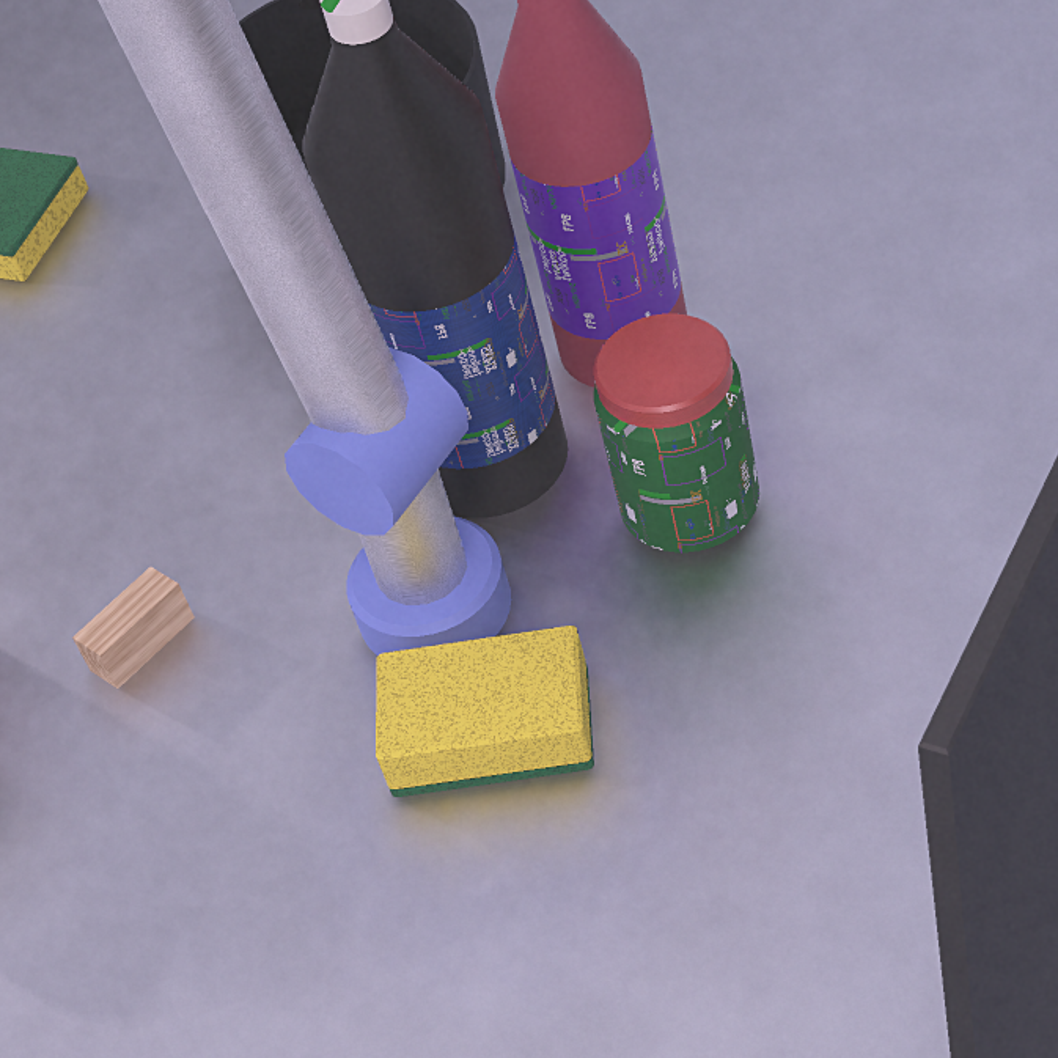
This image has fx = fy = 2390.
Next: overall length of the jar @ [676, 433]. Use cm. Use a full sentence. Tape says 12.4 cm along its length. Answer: The longest visible dimension of the jar @ [676, 433] is 12.4 cm.
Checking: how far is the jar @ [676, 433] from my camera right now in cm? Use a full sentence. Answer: The range from the camera to the jar @ [676, 433] is 118.7 cm.
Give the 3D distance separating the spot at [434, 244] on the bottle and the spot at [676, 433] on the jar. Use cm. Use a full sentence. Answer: A string stretched from the spot at [434, 244] on the bottle to the spot at [676, 433] on the jar would measure 15.1 cm.
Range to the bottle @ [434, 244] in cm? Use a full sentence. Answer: The camera sees the bottle @ [434, 244] at a depth of 114.5 cm.
